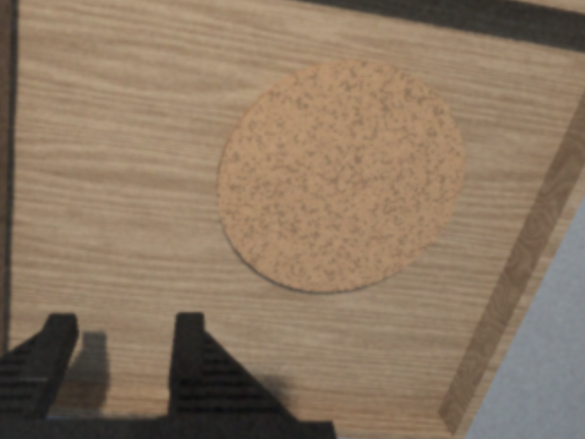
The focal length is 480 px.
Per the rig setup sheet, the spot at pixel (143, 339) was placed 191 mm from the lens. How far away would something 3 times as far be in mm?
573
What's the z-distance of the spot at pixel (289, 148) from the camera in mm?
162
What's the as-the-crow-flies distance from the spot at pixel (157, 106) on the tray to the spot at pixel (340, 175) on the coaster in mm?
67
